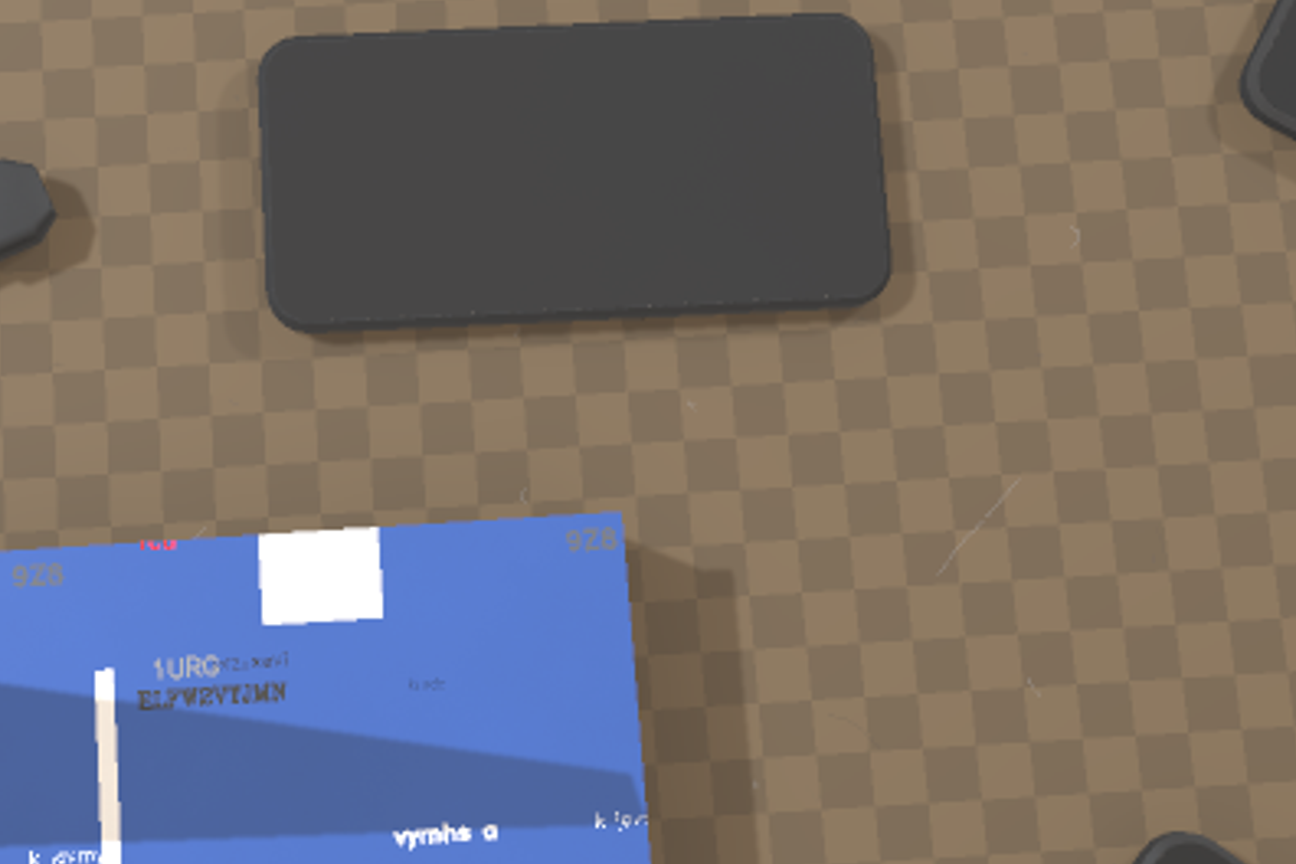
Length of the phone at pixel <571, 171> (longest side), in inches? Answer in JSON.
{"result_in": 5.6}
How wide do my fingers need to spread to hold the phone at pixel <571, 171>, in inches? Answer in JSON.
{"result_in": 2.7}
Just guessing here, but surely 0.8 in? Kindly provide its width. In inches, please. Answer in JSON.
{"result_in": 2.7}
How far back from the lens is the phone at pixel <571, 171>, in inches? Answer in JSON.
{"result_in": 20.5}
